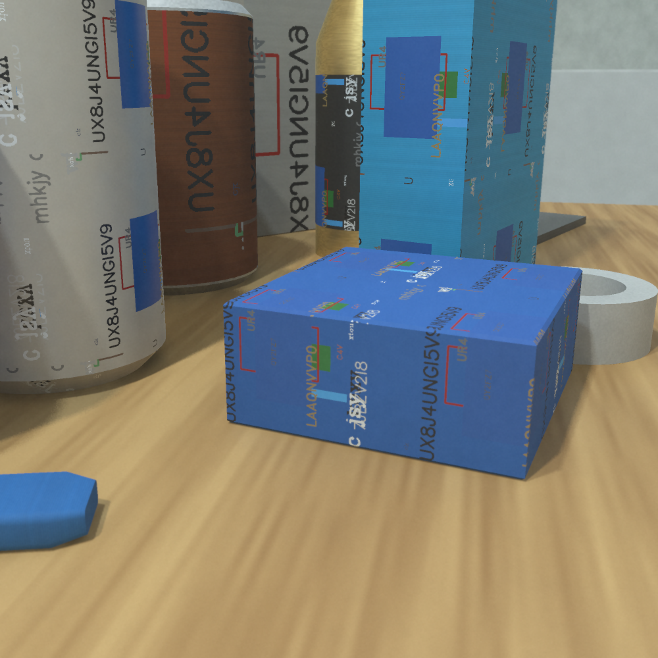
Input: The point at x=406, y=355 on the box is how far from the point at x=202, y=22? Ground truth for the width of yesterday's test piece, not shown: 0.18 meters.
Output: 0.175 meters
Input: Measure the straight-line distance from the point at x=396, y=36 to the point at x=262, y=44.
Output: 0.168 meters
